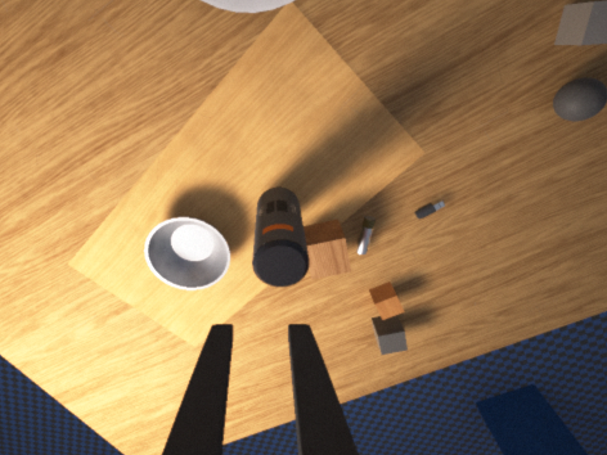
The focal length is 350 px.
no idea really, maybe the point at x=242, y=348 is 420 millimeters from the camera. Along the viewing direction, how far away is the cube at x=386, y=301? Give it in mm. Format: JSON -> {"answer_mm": 490}
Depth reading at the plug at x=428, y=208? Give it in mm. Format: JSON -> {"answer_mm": 451}
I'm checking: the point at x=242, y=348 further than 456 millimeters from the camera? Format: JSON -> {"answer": true}
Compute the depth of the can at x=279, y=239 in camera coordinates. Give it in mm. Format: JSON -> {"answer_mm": 316}
